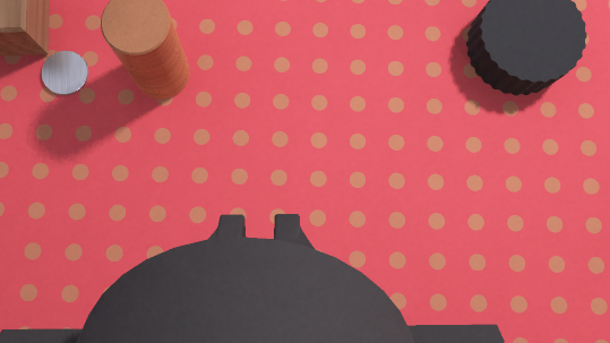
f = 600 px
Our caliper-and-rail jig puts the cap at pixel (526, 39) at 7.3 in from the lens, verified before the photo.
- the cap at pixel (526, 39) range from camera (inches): 7.3
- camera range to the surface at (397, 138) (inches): 7.5
